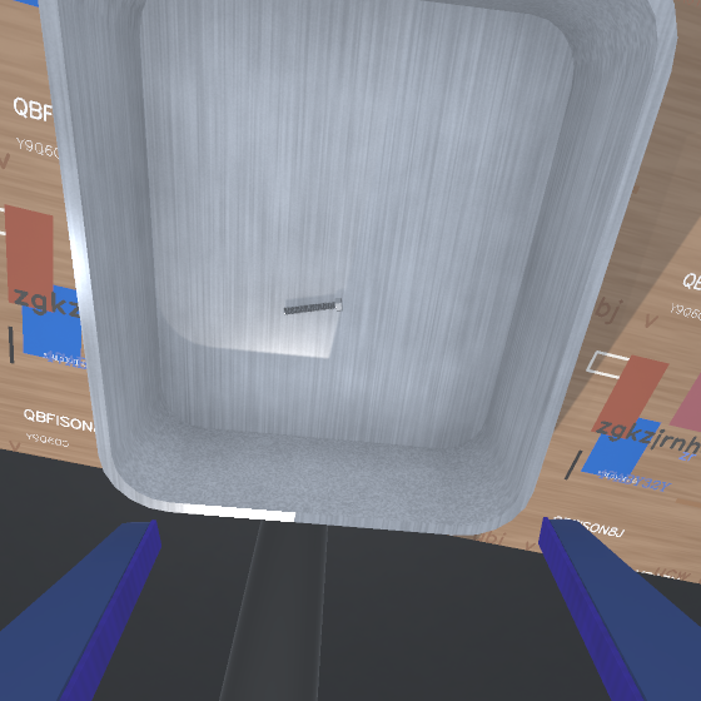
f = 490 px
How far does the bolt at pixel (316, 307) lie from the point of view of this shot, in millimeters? The depth of the bolt at pixel (316, 307) is 244 millimeters.
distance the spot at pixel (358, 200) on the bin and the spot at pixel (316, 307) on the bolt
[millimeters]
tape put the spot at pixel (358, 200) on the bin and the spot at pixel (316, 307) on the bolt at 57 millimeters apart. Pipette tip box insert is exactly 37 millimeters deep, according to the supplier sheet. A string stretched from the spot at pixel (358, 200) on the bin to the spot at pixel (316, 307) on the bolt would measure 57 millimeters.
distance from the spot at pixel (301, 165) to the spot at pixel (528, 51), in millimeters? The Euclidean distance from the spot at pixel (301, 165) to the spot at pixel (528, 51) measures 110 millimeters.
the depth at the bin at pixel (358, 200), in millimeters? The camera sees the bin at pixel (358, 200) at a depth of 234 millimeters.
